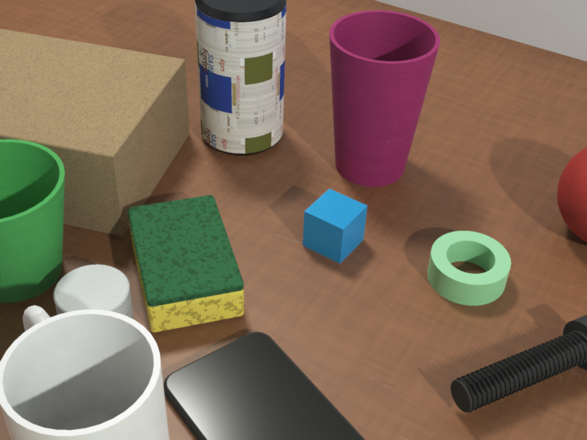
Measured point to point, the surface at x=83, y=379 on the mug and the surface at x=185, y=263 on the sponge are 4.1 in apart.
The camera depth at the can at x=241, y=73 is 23.8 in.
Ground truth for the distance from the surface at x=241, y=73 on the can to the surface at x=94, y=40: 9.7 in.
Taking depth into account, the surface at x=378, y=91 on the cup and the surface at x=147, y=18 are 13.7 in apart.
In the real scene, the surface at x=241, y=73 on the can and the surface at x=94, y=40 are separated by 9.7 in, point to point.
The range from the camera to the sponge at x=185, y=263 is 20.4 in.
